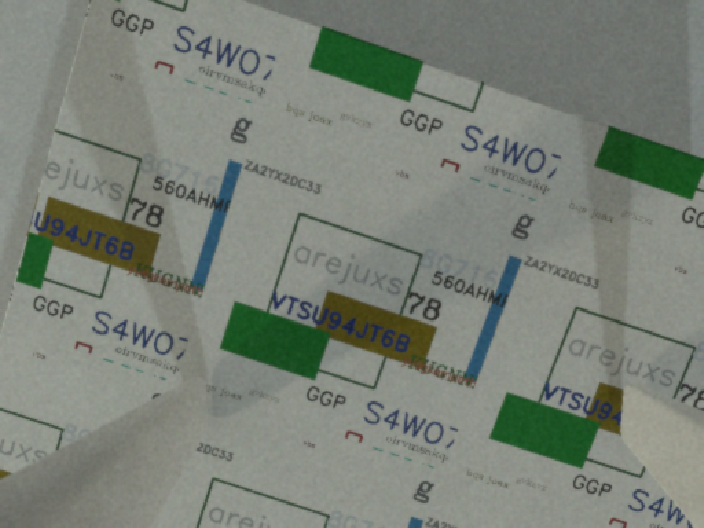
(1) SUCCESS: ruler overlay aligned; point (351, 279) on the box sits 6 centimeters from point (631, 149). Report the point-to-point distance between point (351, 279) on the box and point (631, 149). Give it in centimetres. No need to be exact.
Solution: 6 centimeters.
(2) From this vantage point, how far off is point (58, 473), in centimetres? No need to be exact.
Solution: 6 centimeters.
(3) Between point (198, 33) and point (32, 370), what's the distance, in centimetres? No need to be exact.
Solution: 8 centimeters.
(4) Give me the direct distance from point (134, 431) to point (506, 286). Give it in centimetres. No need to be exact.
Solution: 7 centimeters.
